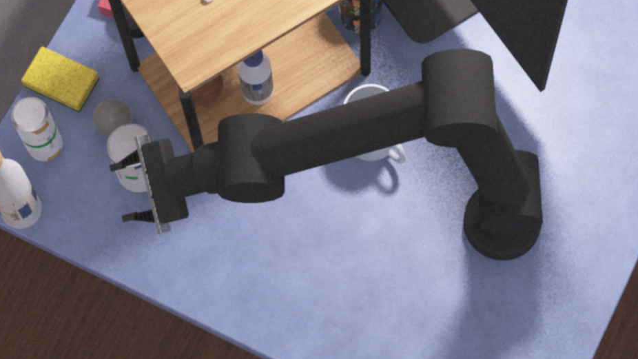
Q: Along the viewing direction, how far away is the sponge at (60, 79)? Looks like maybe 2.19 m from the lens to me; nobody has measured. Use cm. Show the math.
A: True span ~ 6.7 cm
Edges: (51, 99), (69, 59)
Span in the image = sqrt((69 - 51)**2 + (99 - 59)**2) = 44 px
Focal length ~ 1730 px
Distance = focal length * true span / span in the image = 1730 * 6.7 / 44 = 263.4 cm
